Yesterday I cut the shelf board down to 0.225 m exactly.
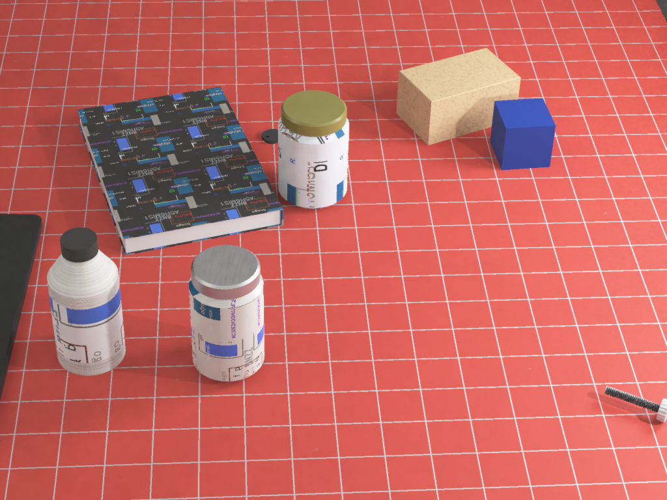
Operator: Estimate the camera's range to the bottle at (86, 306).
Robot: approximately 1.17 m
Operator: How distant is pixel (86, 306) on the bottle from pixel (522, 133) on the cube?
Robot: approximately 0.505 m
